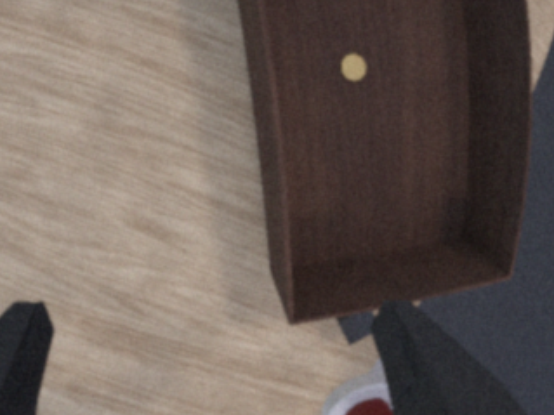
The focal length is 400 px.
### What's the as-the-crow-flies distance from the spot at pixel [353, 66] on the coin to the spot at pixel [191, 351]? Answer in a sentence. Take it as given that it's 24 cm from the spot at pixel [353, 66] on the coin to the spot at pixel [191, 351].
The straight-line distance between the spot at pixel [353, 66] on the coin and the spot at pixel [191, 351] is 24 cm.

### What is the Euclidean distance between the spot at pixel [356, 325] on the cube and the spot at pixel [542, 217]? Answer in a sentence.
The Euclidean distance from the spot at pixel [356, 325] on the cube to the spot at pixel [542, 217] measures 108.6 cm.

